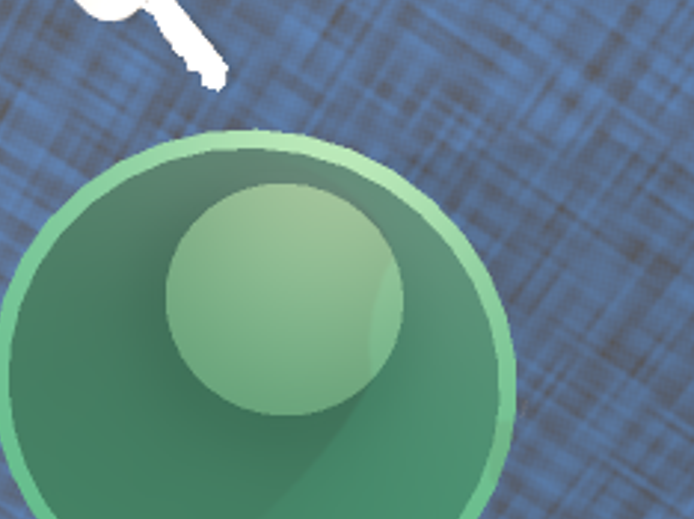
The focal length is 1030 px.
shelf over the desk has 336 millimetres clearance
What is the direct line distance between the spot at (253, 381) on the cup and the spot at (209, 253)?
34 millimetres
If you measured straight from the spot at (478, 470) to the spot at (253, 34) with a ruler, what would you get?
118 millimetres
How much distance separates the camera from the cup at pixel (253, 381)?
256 millimetres
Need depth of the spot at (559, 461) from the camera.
263 millimetres
